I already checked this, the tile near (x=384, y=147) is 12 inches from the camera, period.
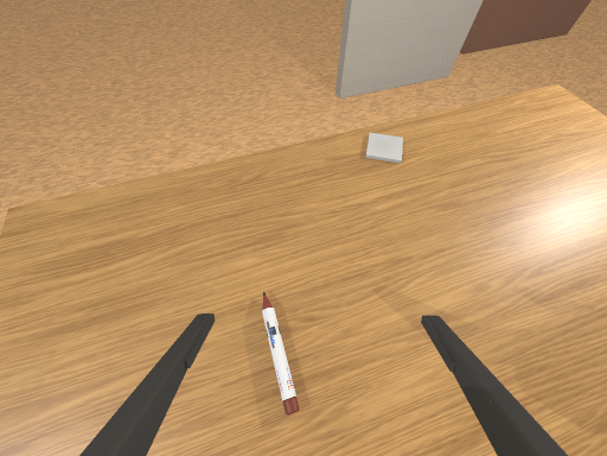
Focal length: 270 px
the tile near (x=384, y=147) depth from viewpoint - 12 inches.
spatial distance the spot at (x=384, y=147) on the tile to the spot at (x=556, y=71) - 71 inches.
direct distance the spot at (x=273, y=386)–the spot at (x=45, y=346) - 7 inches.
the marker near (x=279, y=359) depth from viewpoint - 7 inches.
